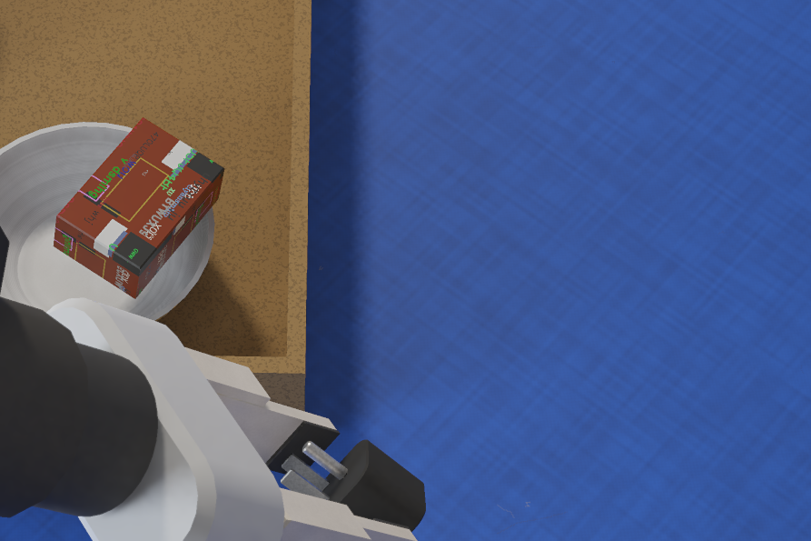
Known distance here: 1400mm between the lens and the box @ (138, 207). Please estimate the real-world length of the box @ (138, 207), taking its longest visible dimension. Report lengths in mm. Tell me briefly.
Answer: The longest visible dimension of the box @ (138, 207) is 96mm.
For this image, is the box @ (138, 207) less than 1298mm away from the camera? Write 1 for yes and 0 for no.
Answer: 0
